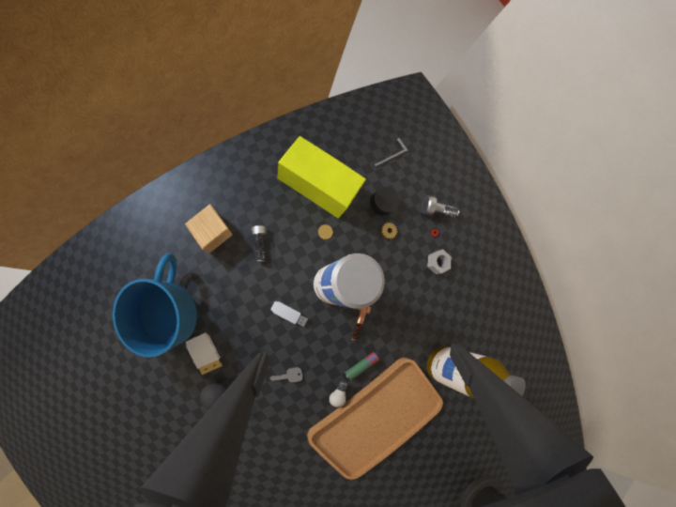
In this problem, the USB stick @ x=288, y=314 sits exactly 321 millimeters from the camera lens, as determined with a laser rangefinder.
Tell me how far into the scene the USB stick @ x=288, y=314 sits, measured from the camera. 321 millimeters.
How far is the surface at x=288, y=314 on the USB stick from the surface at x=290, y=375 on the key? Around 73 millimeters.
